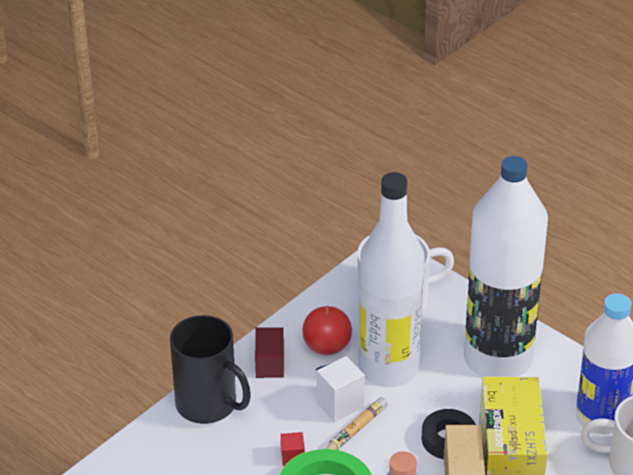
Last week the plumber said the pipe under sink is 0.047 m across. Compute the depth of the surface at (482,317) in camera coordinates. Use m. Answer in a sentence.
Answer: Along the camera's viewing axis, the surface at (482,317) is 2.2 m out.
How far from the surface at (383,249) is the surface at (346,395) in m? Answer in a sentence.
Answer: Between the surface at (346,395) and the surface at (383,249), the distance is 0.2 m.
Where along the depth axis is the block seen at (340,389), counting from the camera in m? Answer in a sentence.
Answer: Seen from the camera, the block seen at (340,389) lies at a depth of 2.2 m.
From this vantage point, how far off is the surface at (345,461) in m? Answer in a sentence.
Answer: Along the camera's viewing axis, the surface at (345,461) is 2.2 m out.
